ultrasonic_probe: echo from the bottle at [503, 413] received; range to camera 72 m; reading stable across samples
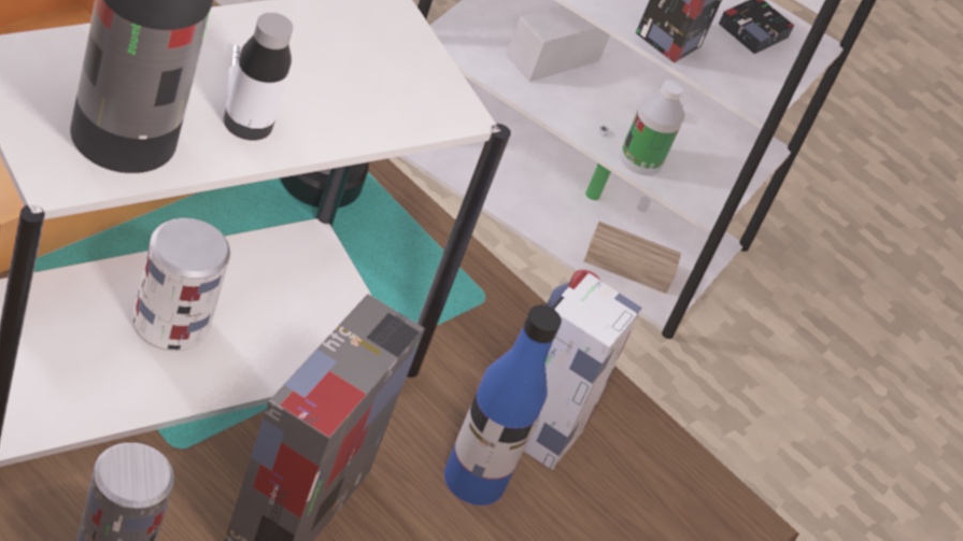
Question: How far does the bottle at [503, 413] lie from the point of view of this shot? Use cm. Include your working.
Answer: 72 m can't be right, so I'll go by the picture.
Actual size ~ 5.8 cm
Endpoints: (477, 391), (537, 417)
Size in the image = sqrt((537 - 477)**2 + (417 - 391)**2) = 65 px
Focal length ~ 2160 px
Depth = focal length * actual size / size in the image = 2160 * 5.8 / 65 = 192.7 cm
